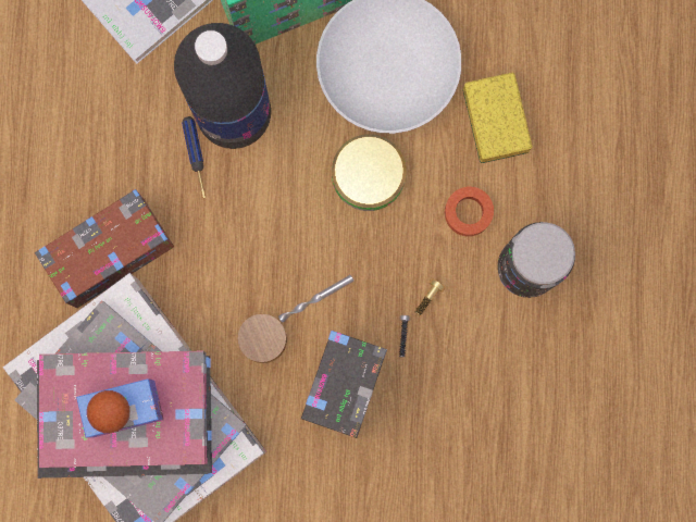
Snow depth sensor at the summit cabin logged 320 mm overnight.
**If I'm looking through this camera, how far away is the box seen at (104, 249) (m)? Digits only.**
1.7

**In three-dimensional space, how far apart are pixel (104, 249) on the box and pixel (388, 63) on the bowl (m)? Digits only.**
0.4

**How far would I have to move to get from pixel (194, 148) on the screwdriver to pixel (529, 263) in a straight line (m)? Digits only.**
0.42

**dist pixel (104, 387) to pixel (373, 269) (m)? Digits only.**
0.35

